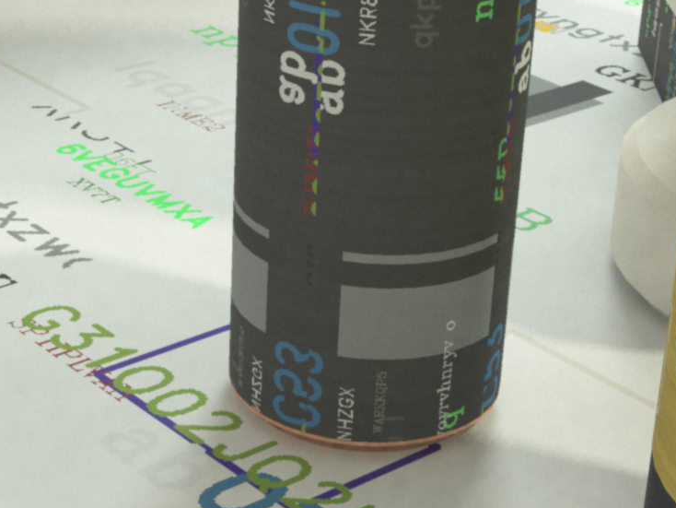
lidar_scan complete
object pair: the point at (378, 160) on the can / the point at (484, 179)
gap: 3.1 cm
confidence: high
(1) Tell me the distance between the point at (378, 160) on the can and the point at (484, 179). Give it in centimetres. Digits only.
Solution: 3.1
